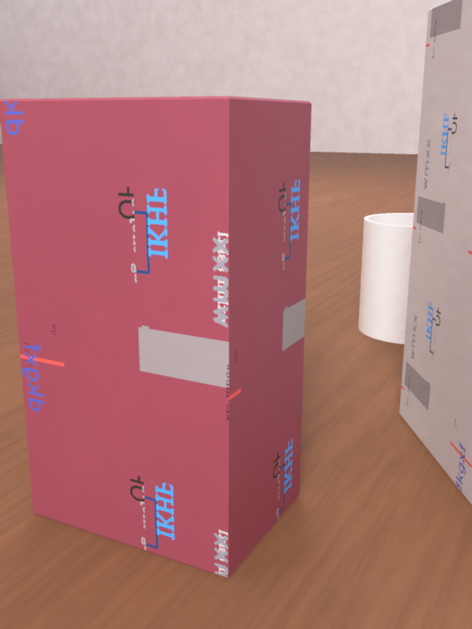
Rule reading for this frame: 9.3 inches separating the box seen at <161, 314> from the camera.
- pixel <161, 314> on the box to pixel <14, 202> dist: 2.8 inches.
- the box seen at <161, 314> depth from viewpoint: 9.3 inches.
